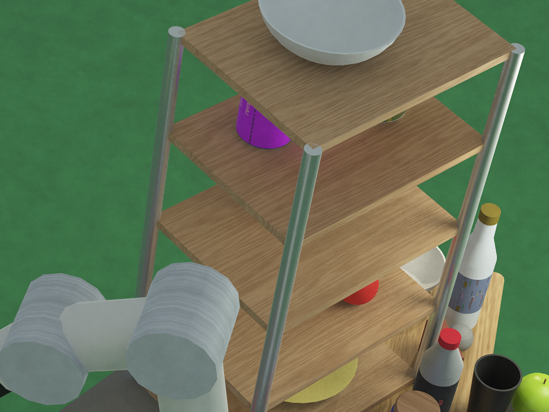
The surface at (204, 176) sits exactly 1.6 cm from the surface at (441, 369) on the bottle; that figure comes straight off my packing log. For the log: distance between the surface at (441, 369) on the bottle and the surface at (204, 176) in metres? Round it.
Roughly 1.6 m. The 1.6 cm figure must have the wrong number or unit.
